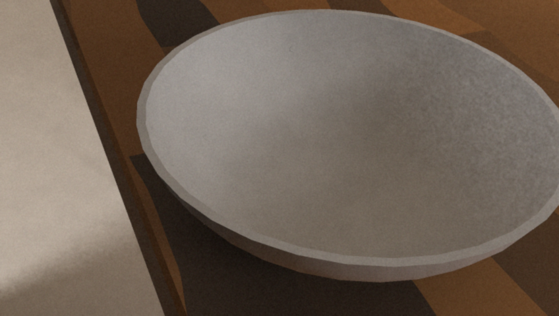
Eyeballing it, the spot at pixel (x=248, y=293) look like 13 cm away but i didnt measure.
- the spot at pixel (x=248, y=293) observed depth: 21 cm
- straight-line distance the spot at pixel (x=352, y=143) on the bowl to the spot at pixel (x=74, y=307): 107 cm
